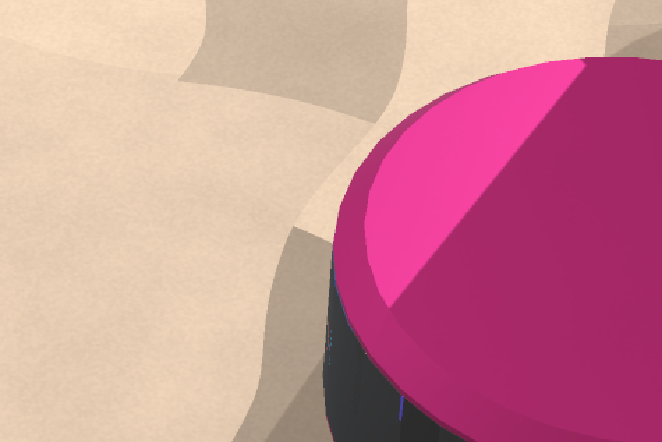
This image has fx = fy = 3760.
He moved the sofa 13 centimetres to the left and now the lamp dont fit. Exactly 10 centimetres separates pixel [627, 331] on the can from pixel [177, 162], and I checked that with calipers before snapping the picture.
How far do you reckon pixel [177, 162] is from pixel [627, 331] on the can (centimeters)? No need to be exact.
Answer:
10
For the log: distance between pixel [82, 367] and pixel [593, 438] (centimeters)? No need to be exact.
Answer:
9
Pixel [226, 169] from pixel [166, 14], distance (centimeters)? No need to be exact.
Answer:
4
